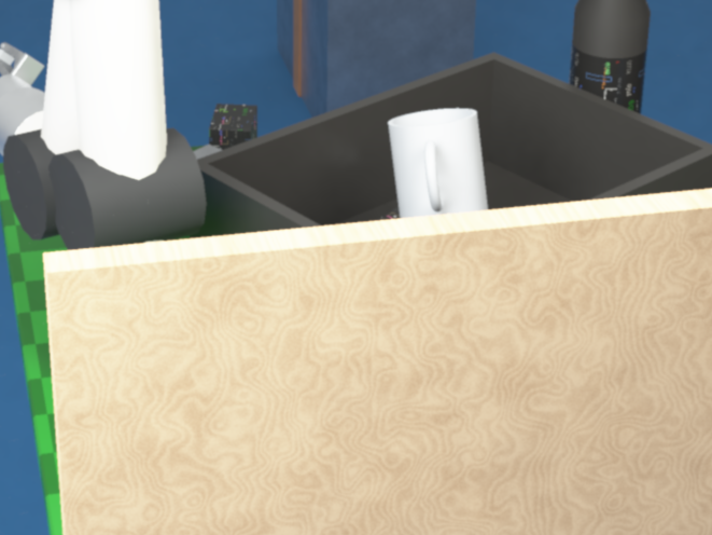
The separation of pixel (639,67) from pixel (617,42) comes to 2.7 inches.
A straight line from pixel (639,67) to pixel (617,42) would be 2.7 inches long.
